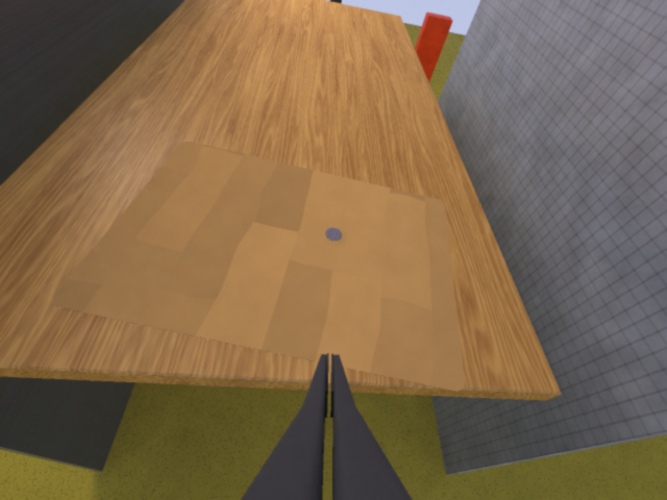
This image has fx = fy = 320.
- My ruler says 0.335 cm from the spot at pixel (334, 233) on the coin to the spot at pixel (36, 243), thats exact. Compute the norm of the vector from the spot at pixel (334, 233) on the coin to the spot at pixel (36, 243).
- About 0.335 m, going by the photo. Is 0.335 cm a typo?
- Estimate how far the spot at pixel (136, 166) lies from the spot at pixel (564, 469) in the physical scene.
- About 1.522 m.
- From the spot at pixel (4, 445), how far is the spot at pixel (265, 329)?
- About 0.605 m.
